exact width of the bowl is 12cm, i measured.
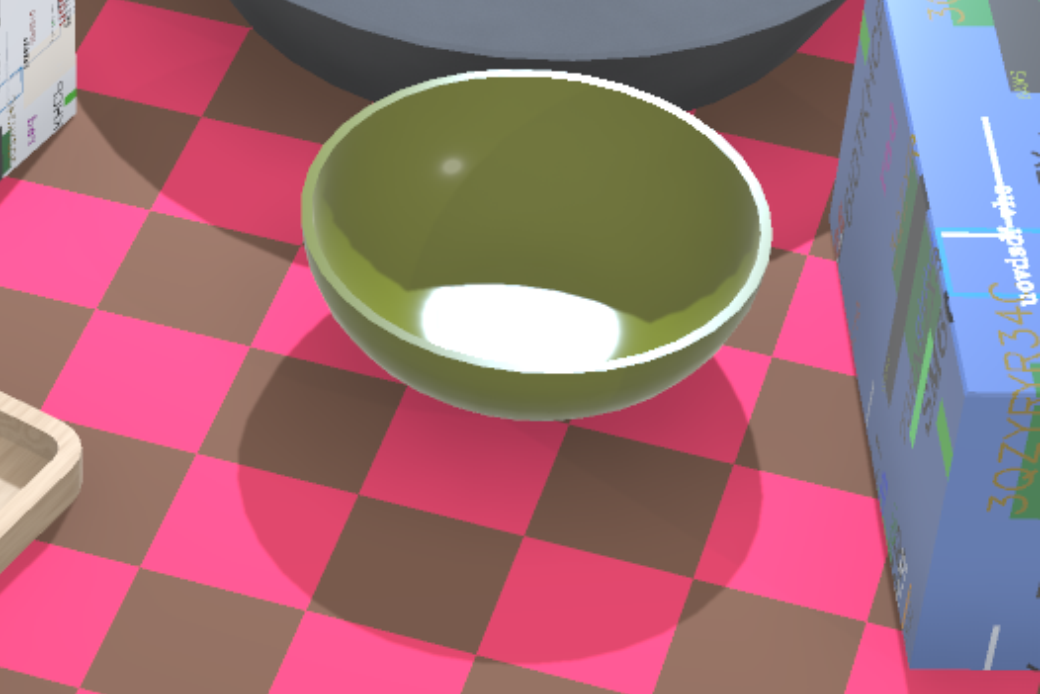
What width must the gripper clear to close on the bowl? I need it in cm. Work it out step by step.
Actual size = 12.0 cm, as given
So the width is 12.0 cm.
